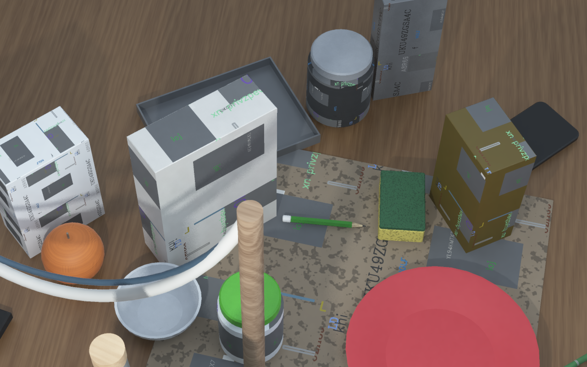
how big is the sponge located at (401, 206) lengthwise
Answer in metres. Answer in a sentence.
The true length of the sponge located at (401, 206), not its pixel size, is 0.09 metres.

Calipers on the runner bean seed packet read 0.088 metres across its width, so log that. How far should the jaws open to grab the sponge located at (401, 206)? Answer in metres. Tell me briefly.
Measured across, the sponge located at (401, 206) comes to 0.06 metres.

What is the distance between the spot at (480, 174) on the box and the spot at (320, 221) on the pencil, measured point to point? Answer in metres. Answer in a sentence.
As the crow flies, the spot at (480, 174) on the box to the spot at (320, 221) on the pencil is 0.23 metres.

